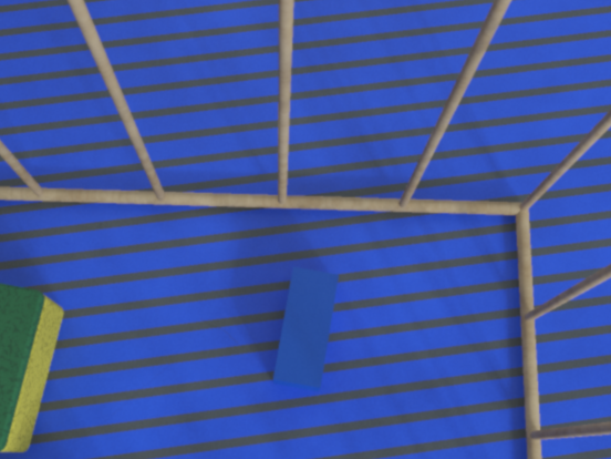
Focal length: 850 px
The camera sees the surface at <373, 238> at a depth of 14 in.
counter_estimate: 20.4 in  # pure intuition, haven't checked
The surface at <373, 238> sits 14 in from the camera.
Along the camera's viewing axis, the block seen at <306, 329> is 12.9 in out.
